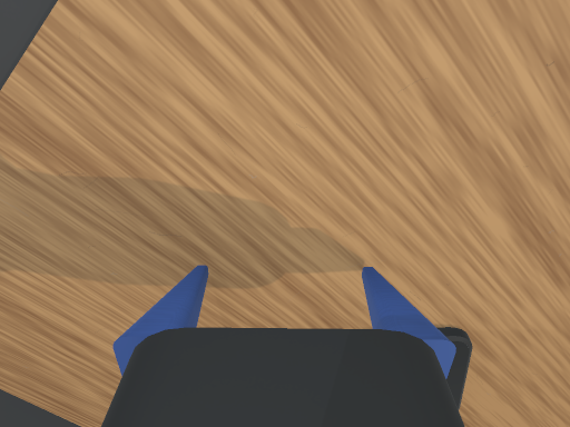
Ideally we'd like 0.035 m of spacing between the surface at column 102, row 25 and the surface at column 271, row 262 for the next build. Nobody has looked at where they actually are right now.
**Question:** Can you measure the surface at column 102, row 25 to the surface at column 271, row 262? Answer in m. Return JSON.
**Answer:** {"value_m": 0.108}

